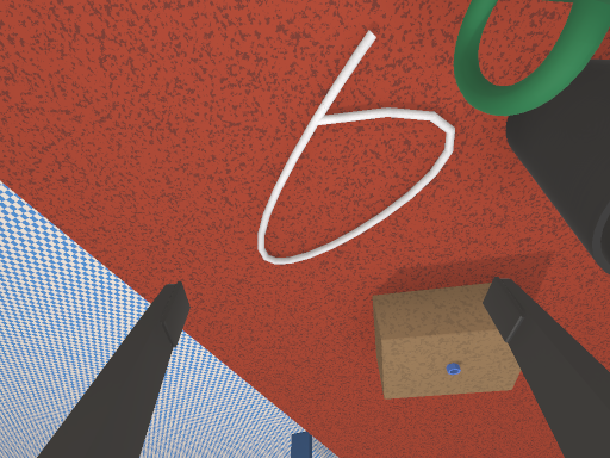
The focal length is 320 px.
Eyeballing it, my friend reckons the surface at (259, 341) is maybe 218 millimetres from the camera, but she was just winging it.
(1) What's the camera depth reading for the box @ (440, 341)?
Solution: Roughly 255 millimetres.
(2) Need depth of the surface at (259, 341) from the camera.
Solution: Close to 340 millimetres.
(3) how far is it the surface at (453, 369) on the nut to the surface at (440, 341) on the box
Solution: Estimated: 37 millimetres.
